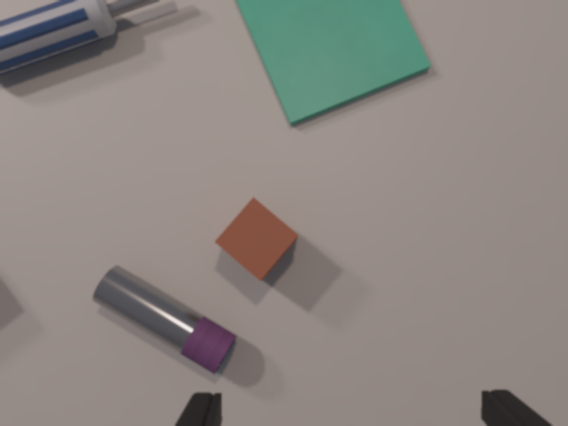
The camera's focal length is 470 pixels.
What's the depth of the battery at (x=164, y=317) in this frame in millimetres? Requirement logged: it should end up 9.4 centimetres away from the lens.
224 millimetres from the camera.
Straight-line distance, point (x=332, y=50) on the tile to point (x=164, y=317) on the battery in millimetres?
About 165 millimetres, straight-line.
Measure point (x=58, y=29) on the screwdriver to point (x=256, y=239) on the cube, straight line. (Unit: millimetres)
Roughly 150 millimetres.
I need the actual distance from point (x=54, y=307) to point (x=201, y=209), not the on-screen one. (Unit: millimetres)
~91 millimetres
